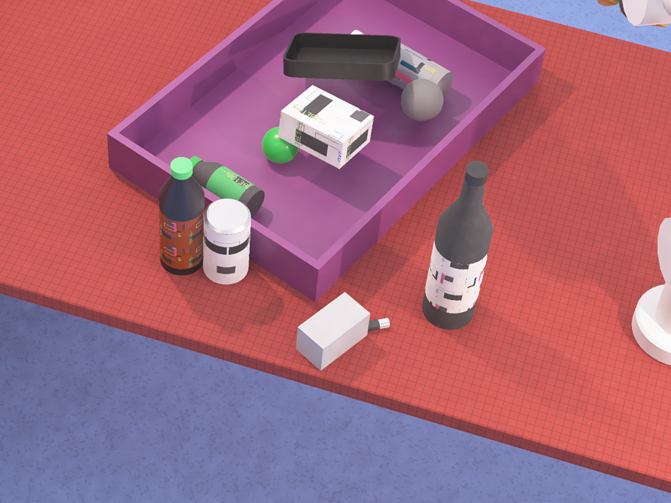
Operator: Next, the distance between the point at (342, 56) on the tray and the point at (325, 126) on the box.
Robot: ~0.2 meters.
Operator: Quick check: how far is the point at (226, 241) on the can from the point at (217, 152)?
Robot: ~0.28 meters.
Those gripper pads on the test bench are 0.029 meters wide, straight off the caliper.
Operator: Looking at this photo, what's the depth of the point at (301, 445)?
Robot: ~3.08 meters.
